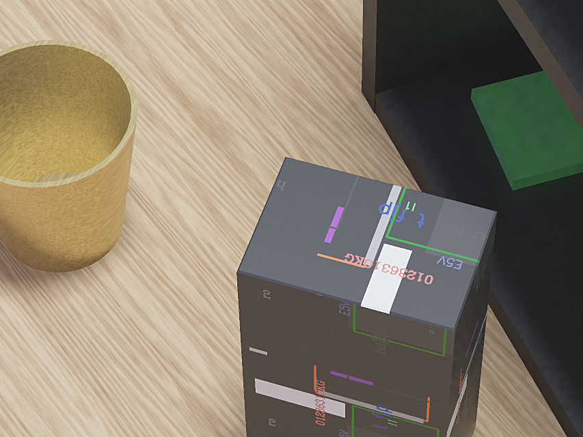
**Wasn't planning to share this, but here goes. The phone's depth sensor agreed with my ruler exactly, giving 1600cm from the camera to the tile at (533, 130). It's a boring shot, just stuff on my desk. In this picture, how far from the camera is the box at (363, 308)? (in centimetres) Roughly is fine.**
The box at (363, 308) sits about 92cm away.

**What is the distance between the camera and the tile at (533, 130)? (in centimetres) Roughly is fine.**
It looks closer to 116cm, so I'd double-check that 1600cm.

